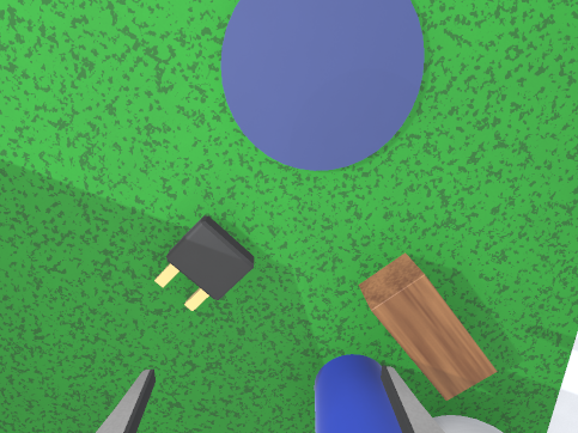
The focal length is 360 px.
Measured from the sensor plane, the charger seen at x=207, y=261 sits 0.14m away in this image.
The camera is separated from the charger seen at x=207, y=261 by 0.14m.
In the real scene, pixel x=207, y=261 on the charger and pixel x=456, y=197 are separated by 0.1m, point to point.
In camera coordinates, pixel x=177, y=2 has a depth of 0.12m.
